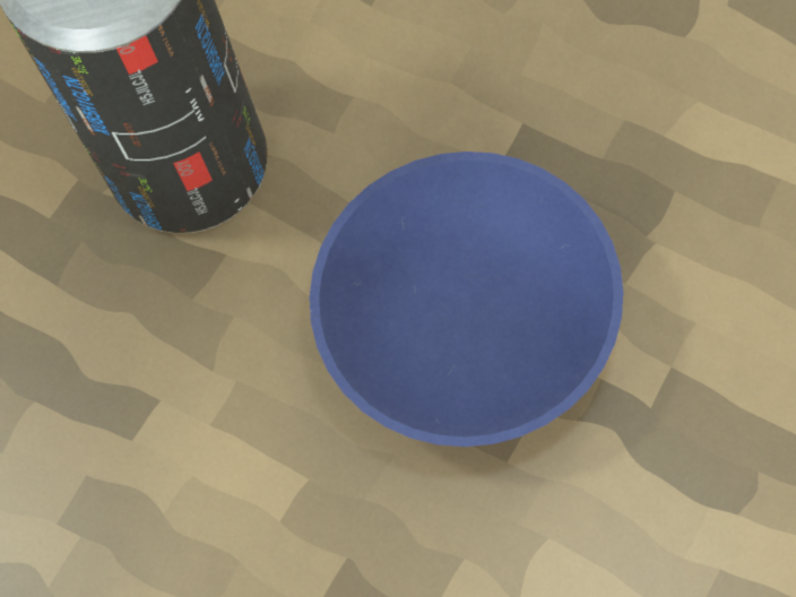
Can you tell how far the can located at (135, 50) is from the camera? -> around 0.474 m
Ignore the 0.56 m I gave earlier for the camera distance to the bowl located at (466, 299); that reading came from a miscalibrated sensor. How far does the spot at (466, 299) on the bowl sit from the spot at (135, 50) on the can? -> around 0.148 m
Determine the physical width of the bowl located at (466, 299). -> around 0.095 m
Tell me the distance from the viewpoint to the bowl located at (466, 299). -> around 0.577 m
